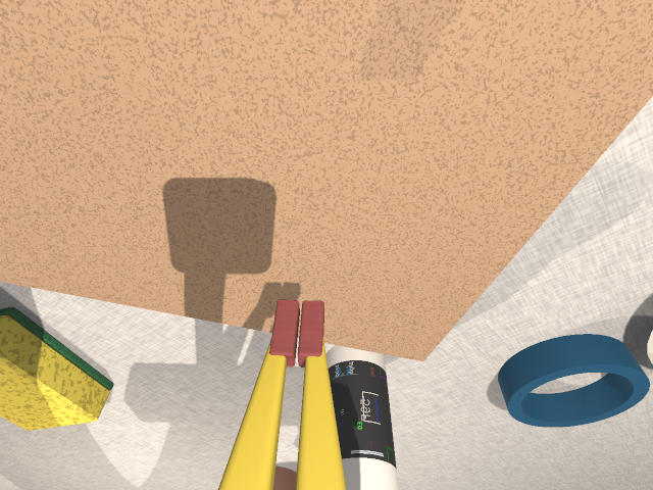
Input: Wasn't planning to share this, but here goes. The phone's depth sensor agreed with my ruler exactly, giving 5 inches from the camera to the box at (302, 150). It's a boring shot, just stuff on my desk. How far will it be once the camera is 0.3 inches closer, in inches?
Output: 4.7 inches
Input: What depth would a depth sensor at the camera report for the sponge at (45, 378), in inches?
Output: 10.8 inches
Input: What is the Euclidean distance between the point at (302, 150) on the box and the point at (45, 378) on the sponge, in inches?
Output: 10.7 inches
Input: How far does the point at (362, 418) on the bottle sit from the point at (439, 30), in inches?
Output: 8.6 inches
